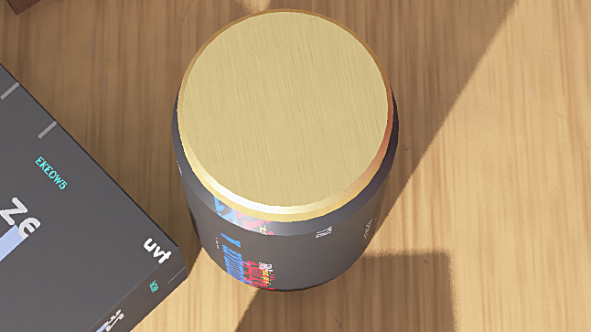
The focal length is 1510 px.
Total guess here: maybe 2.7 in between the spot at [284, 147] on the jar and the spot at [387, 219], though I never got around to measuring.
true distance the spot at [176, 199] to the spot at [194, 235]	0.7 in
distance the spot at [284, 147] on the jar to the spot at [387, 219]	5.3 in
